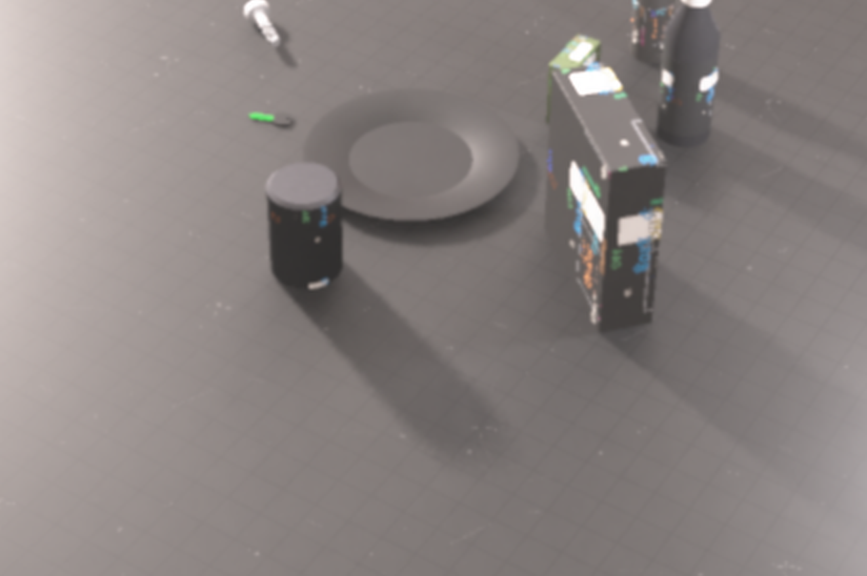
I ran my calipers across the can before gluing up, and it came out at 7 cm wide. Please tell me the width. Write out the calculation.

Real span ≈ 7.0 cm (your figure)
No estimate is needed, so the answer is 7.0 cm.
